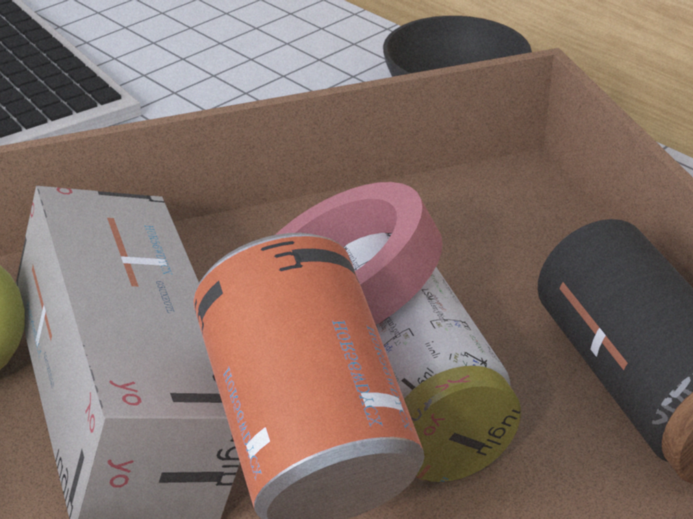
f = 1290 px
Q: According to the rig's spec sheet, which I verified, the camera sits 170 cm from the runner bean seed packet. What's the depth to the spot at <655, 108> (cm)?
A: 108.7 cm
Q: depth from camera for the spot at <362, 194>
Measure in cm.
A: 69.7 cm
